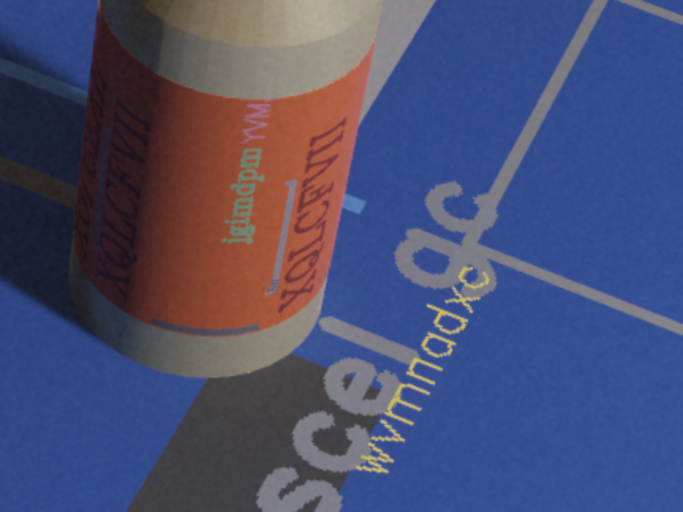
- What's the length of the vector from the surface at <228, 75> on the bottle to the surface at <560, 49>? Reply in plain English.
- About 19.2 cm apart.
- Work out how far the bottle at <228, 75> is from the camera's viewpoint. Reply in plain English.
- About 61.3 cm.
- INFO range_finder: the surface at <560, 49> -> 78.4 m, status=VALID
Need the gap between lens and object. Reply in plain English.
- 78.4 m can't be right. It looks like about 78.4 cm.
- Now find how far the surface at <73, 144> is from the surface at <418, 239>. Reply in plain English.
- Approximately 9.2 cm.
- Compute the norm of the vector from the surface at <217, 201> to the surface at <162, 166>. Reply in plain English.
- Close to 1.5 cm.
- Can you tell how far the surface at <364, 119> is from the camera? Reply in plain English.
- Somewhere near 75.4 cm.
